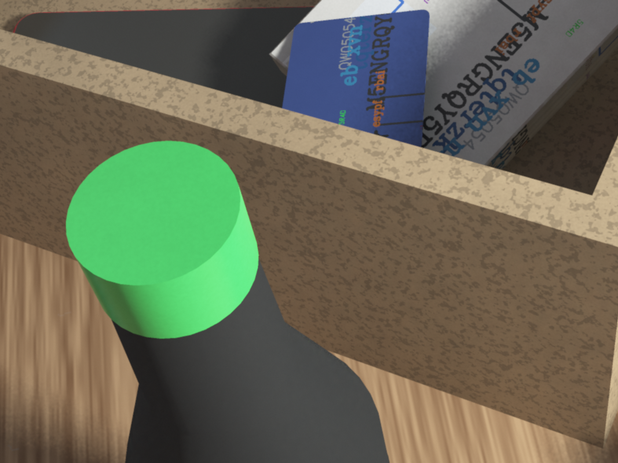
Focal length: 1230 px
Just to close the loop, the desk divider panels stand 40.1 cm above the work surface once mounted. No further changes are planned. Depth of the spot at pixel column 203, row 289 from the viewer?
20.3 cm.
